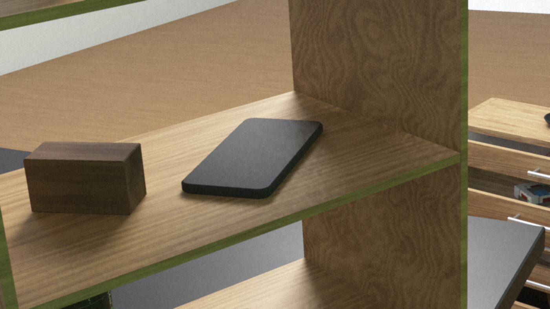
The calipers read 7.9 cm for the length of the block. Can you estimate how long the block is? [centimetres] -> 7.9 cm, going by the figure you gave.
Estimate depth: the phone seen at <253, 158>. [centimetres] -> It's 74.9 cm away.
